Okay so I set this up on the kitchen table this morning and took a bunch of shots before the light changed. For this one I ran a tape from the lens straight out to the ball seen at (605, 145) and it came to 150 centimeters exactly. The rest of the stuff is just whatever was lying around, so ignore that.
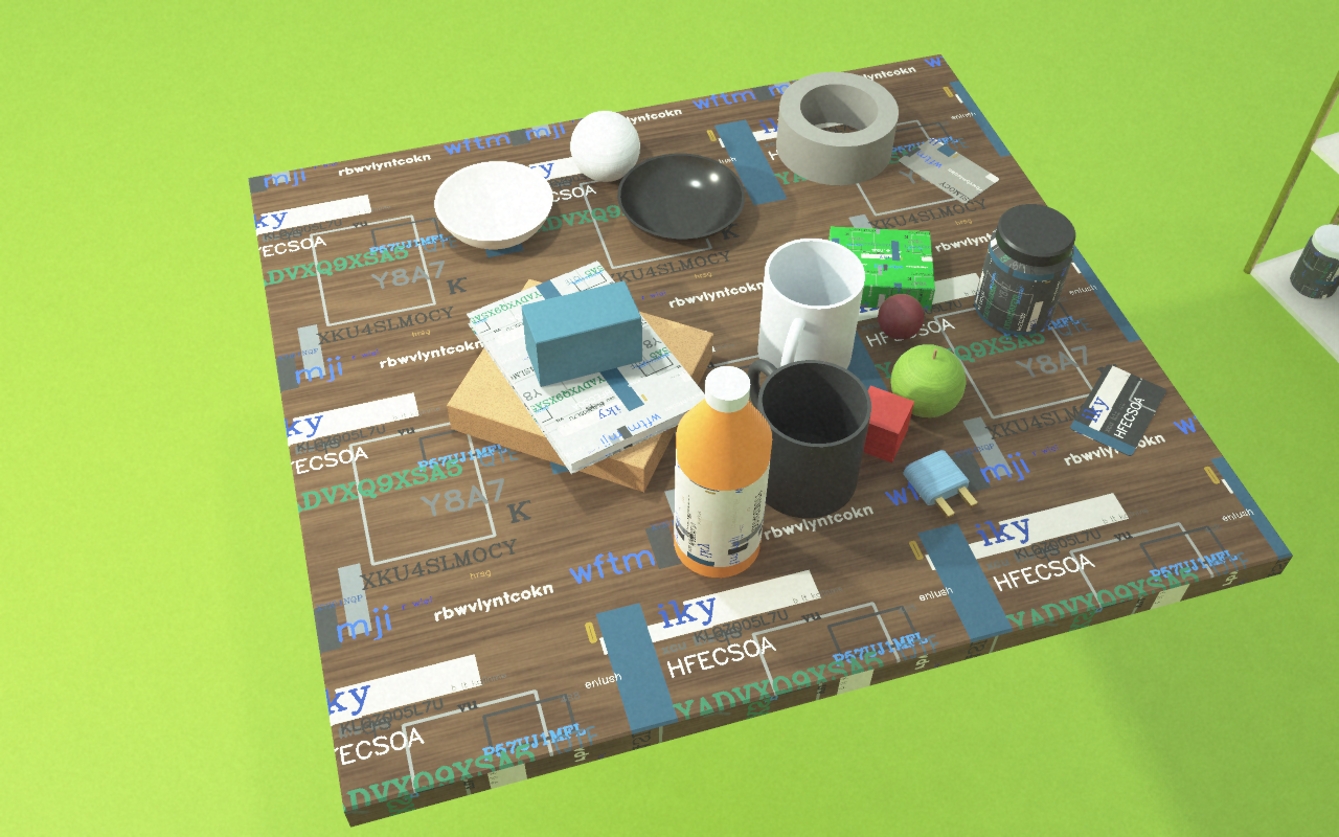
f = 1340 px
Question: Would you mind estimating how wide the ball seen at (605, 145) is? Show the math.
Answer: Depth ≈ 150.0 cm, as given
Edges: (580, 121), (629, 170)
Apparent size = √((629 − 580)² + (170 − 121)²) = 69 px
True size = depth × apparent size / focal length = 150.0 × 69 / 1340 = 7.7 cm
